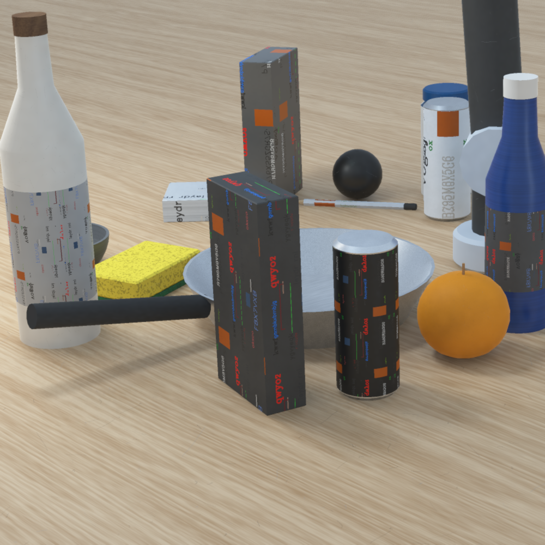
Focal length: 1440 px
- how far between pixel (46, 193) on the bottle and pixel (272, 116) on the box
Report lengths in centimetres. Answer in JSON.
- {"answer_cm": 45.3}
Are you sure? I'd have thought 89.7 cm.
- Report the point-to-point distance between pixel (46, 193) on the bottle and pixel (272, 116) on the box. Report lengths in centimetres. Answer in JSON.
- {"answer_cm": 45.3}
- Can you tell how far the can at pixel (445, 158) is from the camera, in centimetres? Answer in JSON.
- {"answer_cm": 160.3}
